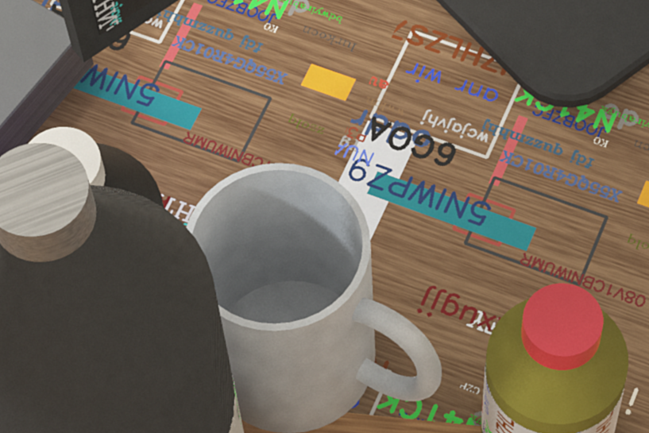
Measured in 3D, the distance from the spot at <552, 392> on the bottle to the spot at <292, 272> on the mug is 16.1 cm.
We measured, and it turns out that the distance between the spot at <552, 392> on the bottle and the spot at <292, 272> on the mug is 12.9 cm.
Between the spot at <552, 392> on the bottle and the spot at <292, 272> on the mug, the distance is 12.9 cm.
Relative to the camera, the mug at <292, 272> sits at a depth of 72.8 cm.
